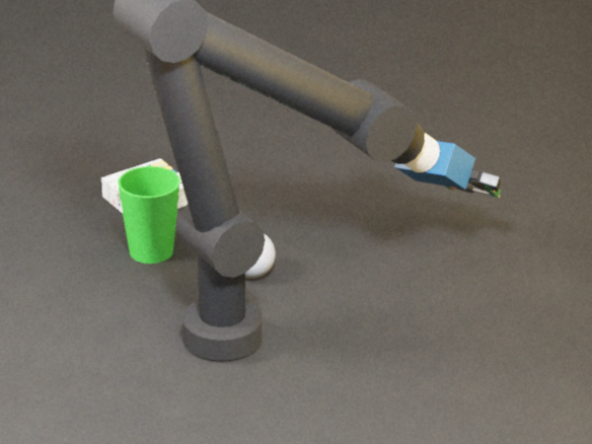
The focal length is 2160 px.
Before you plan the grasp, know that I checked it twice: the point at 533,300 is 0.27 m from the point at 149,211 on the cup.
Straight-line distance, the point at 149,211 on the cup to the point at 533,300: 0.27 m.
